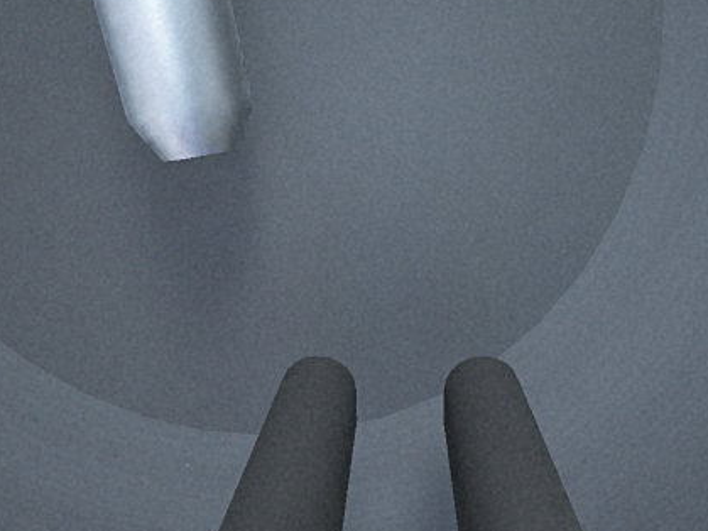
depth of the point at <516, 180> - 10 cm
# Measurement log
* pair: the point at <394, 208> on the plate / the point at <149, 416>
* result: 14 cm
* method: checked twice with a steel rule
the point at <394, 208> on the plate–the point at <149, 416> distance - 14 cm
